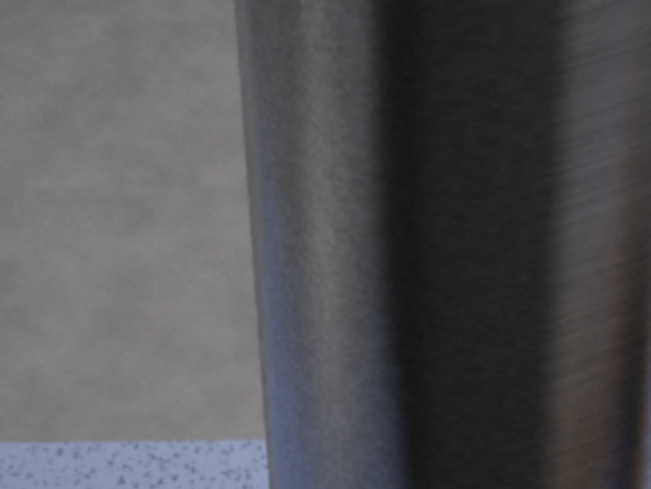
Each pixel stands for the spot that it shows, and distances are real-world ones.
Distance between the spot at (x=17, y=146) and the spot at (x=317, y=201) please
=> ~1914 mm
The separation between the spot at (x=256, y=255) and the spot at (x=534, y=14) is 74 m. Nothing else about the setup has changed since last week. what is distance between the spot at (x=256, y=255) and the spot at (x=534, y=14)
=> That 74 m doesn't fit this picture. I'd estimate 74 mm.
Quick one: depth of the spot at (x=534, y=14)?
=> ~257 mm
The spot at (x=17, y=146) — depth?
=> ~2170 mm
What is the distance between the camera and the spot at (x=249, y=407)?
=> ~1914 mm
